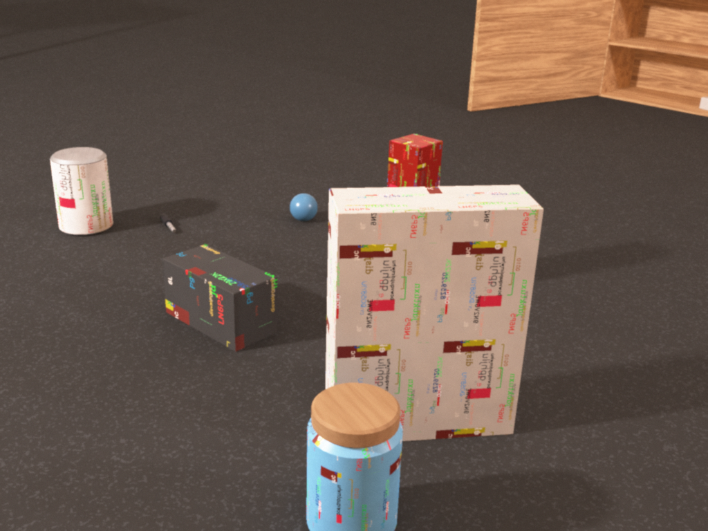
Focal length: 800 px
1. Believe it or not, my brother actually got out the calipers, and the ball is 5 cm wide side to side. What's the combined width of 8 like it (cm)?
40 centimeters
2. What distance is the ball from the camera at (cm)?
148.7 centimeters
